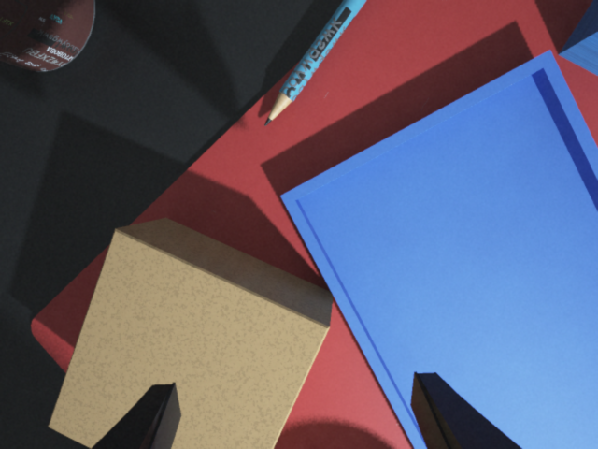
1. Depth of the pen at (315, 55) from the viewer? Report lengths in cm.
roughly 17.5 cm
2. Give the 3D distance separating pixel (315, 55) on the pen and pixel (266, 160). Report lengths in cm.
roughly 5.5 cm
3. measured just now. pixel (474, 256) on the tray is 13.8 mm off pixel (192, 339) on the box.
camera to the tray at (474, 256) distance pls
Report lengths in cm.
roughly 18.3 cm
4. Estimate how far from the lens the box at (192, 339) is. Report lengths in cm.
roughly 15.9 cm
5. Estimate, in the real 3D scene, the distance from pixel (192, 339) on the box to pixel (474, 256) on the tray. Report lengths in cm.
That 13.8 mm doesn't fit this picture. I'd estimate 13.8 cm.
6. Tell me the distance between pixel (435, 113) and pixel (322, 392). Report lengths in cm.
roughly 15.5 cm
